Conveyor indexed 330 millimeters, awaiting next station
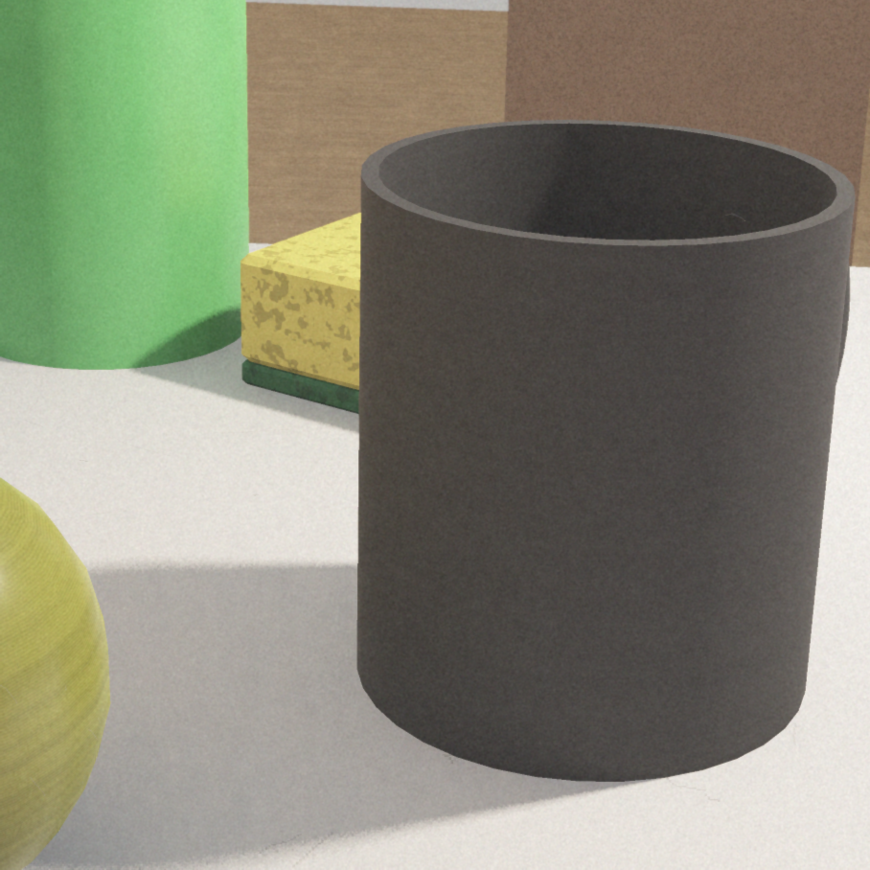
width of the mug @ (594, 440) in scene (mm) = 82
